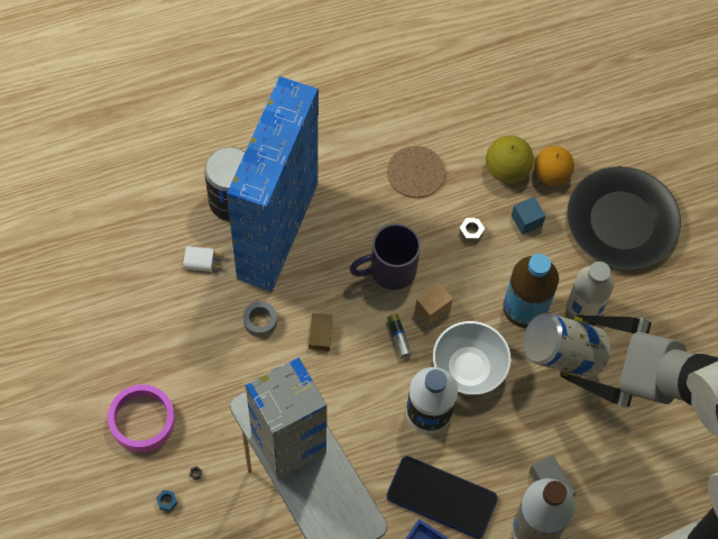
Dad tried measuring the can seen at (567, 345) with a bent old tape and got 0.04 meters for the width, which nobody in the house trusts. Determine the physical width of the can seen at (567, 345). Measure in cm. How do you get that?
Depth ≈ 207.8 cm
Edges: (560, 370), (574, 320)
Span in the image = √((574 - 560)² + (370 - 320)²) = 52 px
Focal length ≈ 1490 px
Physical span = depth · span in the image / focal length = 207.8 · 52 / 1490 = 7.3 cm
